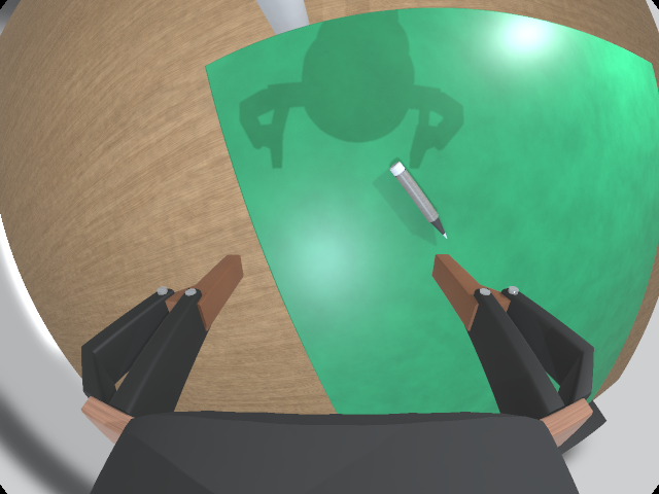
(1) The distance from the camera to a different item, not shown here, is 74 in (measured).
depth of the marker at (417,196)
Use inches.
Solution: 8.1
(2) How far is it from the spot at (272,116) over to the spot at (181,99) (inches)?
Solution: 48.5
